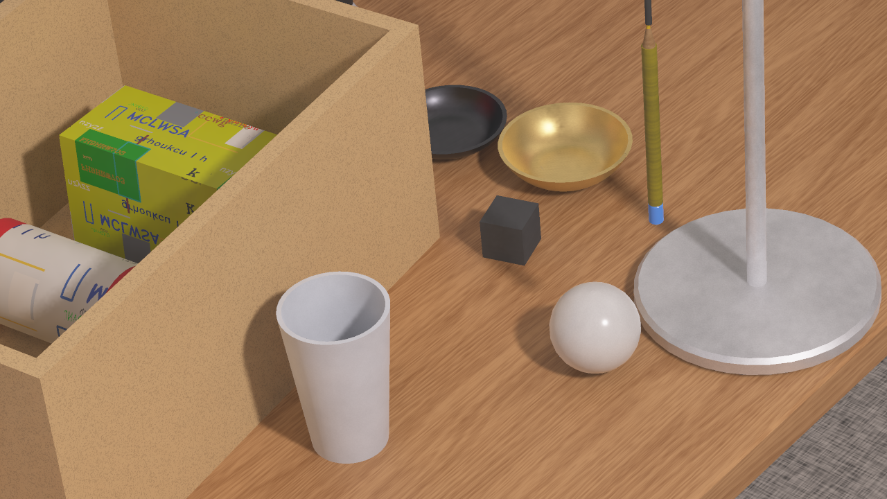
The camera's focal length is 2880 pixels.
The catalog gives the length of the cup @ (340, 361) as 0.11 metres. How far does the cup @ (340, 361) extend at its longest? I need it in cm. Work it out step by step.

Physical size ≈ 11.0 cm (your figure)
No estimate is needed, so the answer is 11.0 cm.
